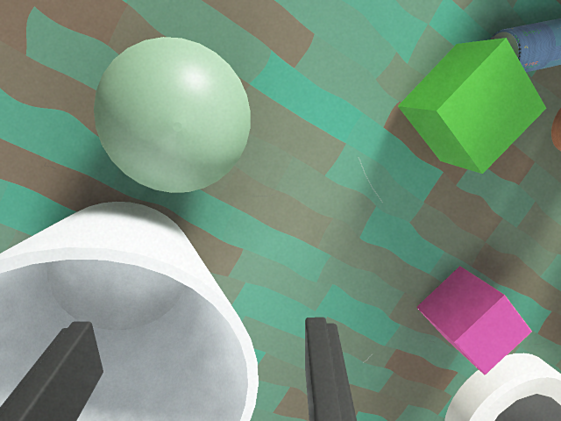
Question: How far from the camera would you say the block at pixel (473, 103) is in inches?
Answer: 6.5

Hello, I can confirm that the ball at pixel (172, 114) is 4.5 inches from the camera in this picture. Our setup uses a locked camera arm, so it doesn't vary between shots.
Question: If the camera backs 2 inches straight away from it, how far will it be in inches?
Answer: 6.5

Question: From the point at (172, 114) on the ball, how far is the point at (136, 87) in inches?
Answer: 0.5

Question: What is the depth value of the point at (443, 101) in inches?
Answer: 6.4

